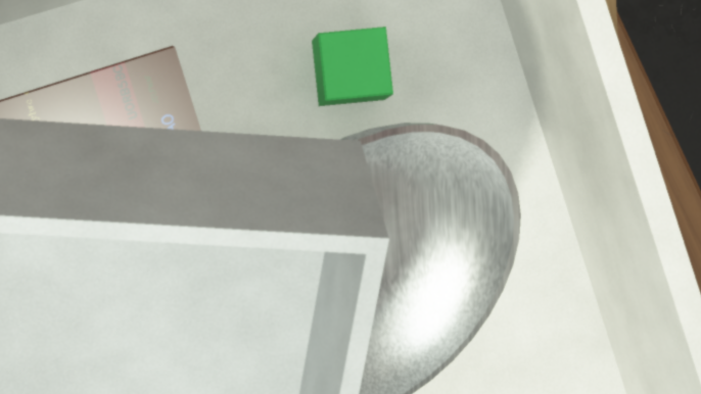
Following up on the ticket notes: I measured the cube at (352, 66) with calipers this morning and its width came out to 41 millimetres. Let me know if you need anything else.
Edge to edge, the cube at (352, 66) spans 41 millimetres.
